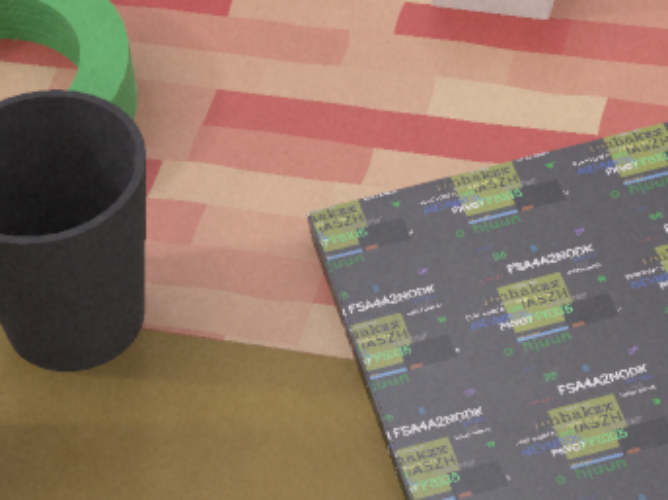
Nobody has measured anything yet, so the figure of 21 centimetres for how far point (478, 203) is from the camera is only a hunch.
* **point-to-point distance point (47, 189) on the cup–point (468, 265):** 14.4 centimetres.
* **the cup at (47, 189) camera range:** 95.6 centimetres.
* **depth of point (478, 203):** 97.1 centimetres.
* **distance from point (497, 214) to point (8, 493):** 19.1 centimetres.
